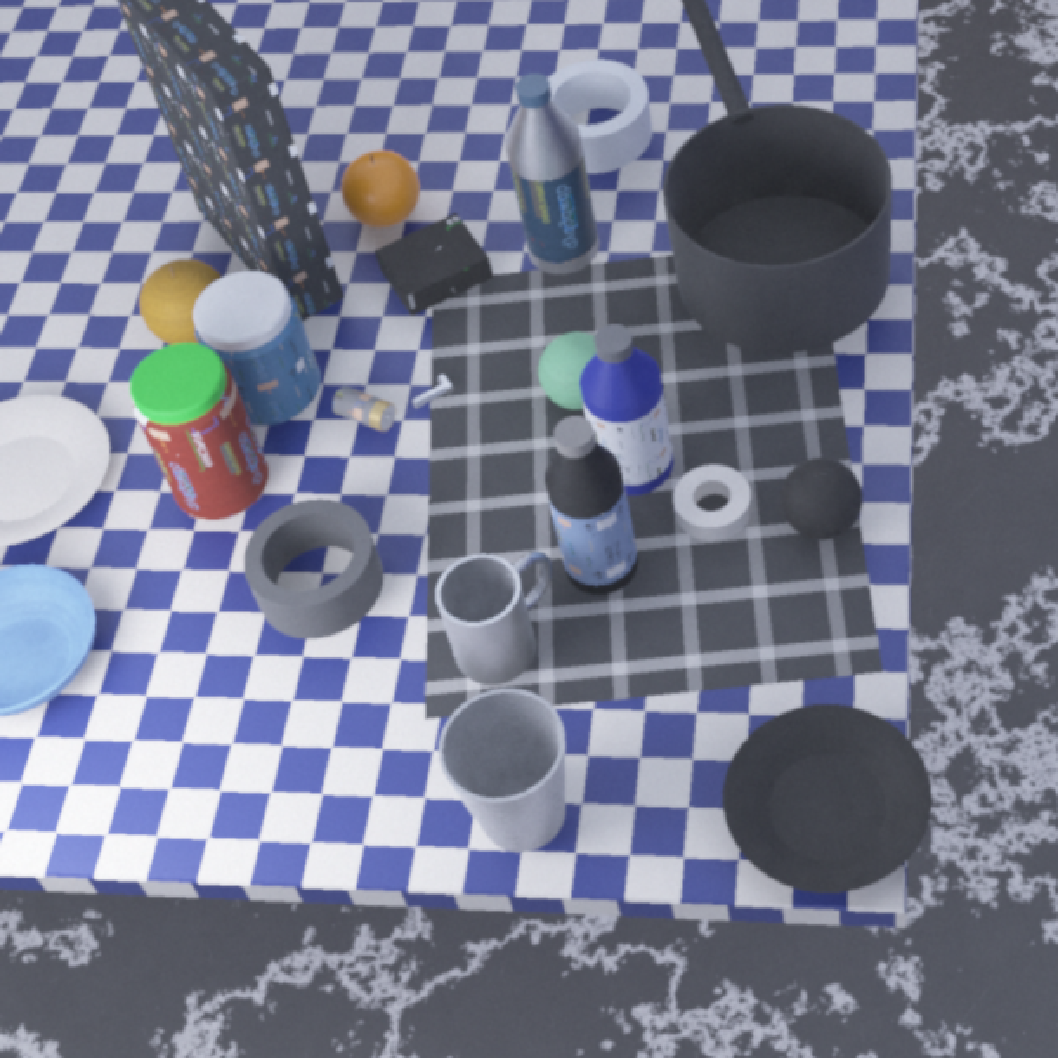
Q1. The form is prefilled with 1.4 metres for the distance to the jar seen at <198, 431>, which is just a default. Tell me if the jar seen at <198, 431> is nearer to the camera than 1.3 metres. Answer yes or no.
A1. no

